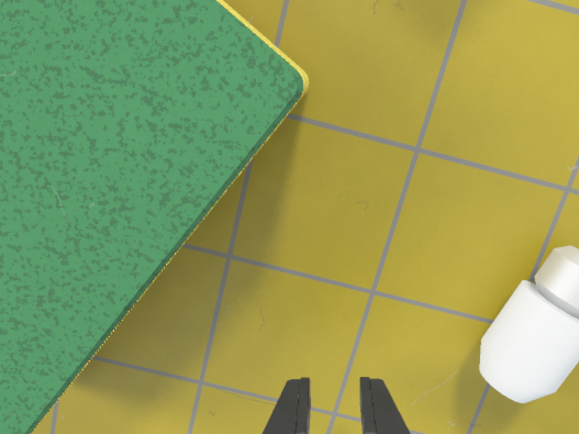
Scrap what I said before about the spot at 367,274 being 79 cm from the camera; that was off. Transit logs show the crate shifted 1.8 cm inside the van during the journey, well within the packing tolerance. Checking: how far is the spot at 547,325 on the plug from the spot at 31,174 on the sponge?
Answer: 11.7 cm
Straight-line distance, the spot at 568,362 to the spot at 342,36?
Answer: 9.6 cm
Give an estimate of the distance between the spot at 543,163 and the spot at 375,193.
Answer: 4.3 cm
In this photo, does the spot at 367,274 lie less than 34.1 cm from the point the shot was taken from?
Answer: Yes
